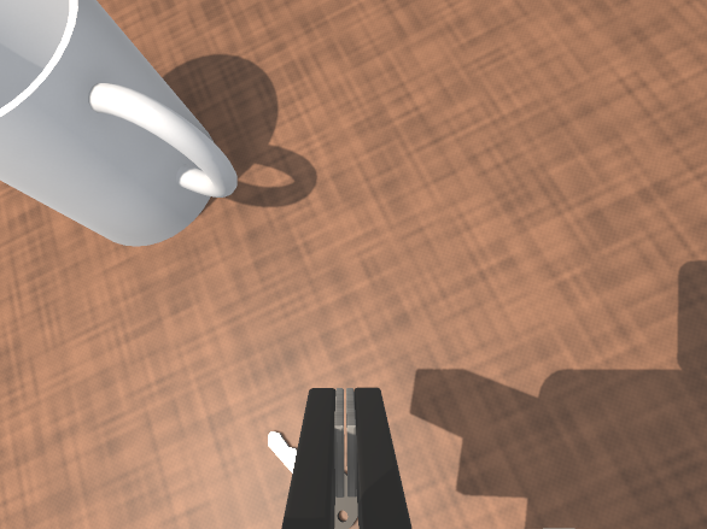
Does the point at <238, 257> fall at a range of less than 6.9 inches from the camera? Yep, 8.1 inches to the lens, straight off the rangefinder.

No

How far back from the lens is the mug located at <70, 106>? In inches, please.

5.6 inches.

